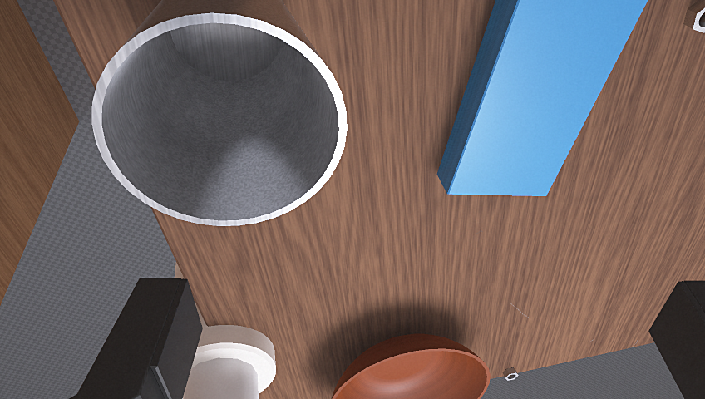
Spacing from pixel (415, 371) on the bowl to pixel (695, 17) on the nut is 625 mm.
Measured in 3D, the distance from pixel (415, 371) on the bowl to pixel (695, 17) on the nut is 625 mm.
